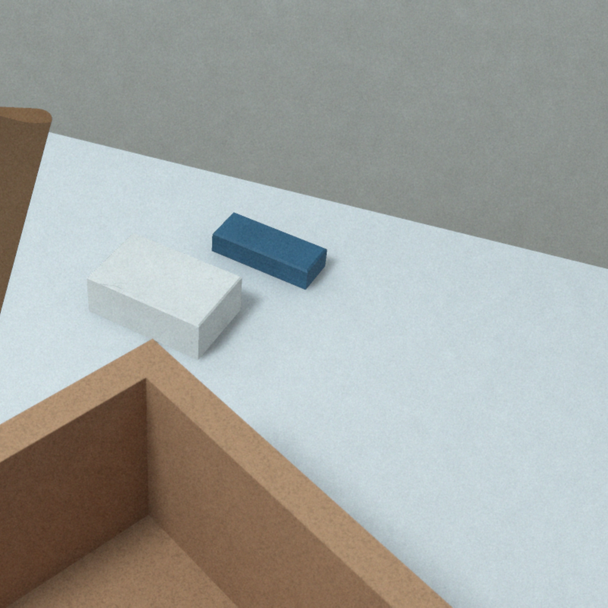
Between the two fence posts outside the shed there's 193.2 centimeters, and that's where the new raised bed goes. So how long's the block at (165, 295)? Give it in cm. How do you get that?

Distance ≈ 48.2 cm
Endpoints: (99, 265), (229, 322)
Apparent size = √((229 - 99)² + (322 - 265)²) = 142 px
Focal length ≈ 1150 px
True size = distance · apparent size / focal length = 48.2 · 142 / 1150 = 6.0 cm
